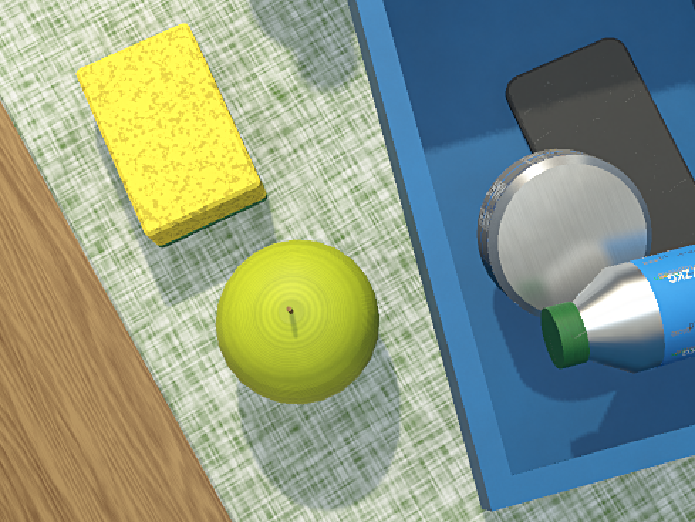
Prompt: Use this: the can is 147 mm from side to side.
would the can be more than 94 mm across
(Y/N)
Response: Y.

